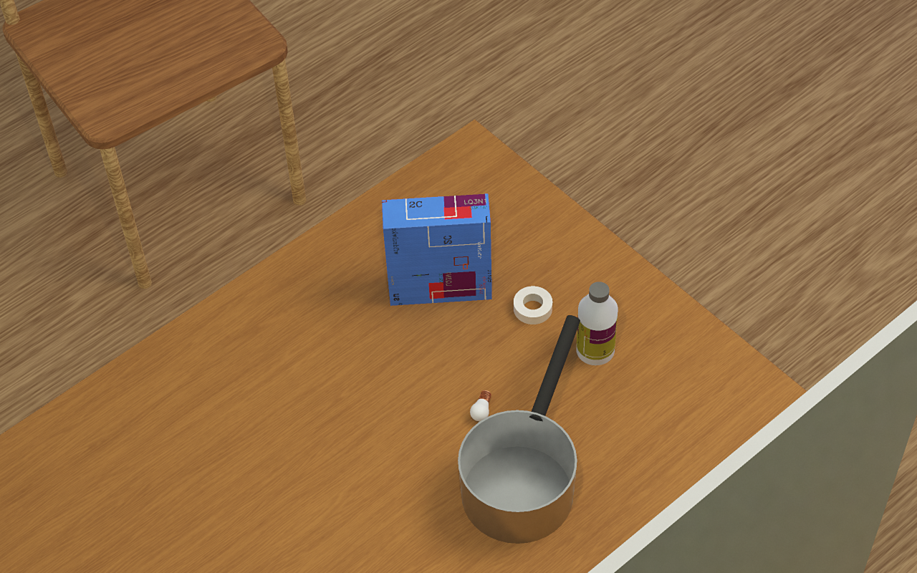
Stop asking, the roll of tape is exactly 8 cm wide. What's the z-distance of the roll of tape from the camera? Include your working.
True size = 8.0 cm (given)
Endpoints: (514, 305), (551, 305)
Size in the image = 551 - 514 = 37 px
Focal length ~ 1730 px
Depth = focal length * true size / size in the image = 1730 * 8.0 / 37 = 374.1 cm
